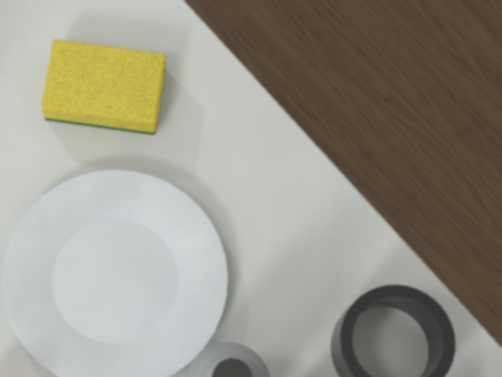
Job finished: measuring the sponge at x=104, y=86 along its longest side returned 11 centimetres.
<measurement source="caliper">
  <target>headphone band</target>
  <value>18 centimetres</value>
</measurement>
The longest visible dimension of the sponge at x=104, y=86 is 11 centimetres.
